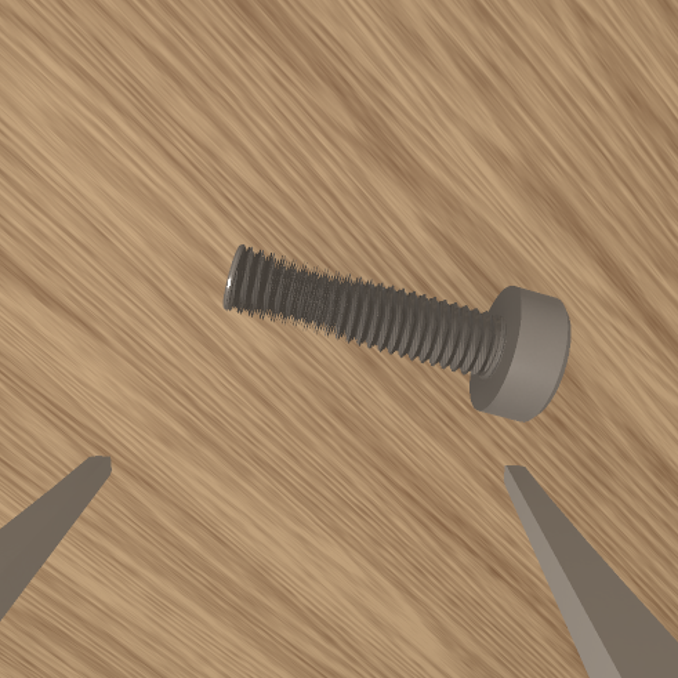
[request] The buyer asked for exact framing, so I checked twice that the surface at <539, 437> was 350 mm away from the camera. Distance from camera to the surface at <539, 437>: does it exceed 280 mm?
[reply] Yes
